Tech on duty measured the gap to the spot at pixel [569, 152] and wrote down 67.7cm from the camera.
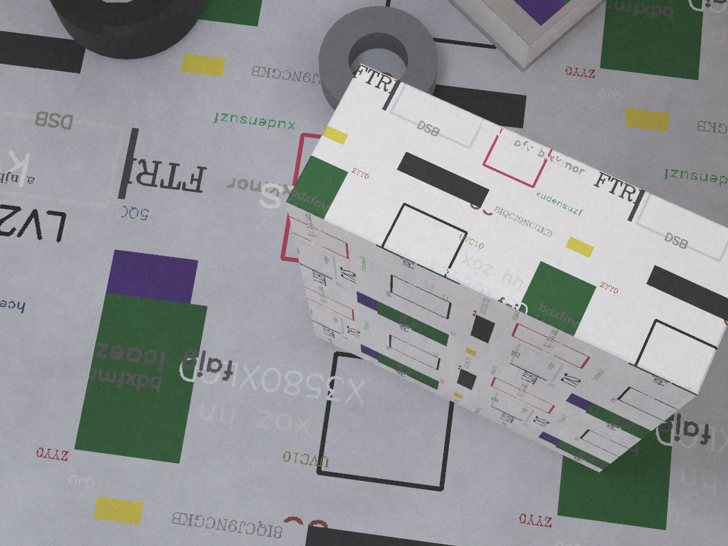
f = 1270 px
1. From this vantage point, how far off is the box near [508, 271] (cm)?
approximately 44.4cm
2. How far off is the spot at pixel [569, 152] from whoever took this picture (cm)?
67.7cm
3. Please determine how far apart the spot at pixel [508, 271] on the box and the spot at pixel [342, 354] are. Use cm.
approximately 21.7cm
